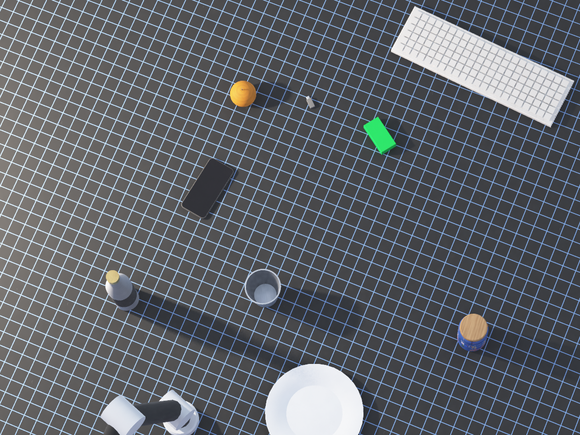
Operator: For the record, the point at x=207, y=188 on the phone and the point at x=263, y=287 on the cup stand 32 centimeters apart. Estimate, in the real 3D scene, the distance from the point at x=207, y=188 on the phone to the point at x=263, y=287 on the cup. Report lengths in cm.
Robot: 32 centimeters
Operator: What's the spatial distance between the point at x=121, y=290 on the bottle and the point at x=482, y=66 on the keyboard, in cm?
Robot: 118 centimeters
